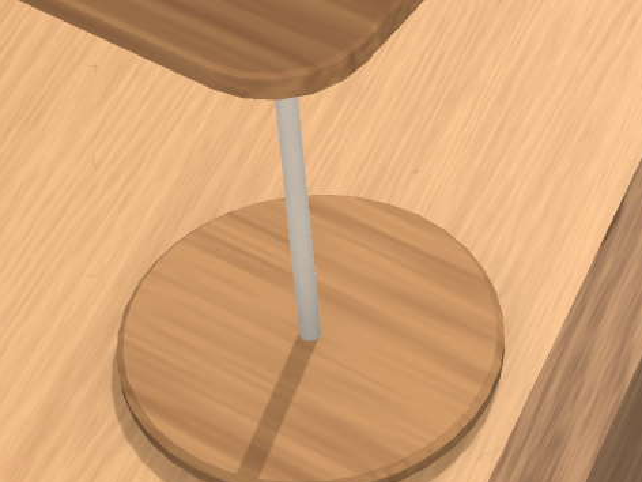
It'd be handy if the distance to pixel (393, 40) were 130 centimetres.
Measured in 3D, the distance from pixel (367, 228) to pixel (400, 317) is 3.5 centimetres.
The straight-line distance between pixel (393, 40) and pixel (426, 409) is 15.2 centimetres.
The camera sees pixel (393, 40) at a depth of 95.9 centimetres.
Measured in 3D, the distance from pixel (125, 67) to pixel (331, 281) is 11.6 centimetres.
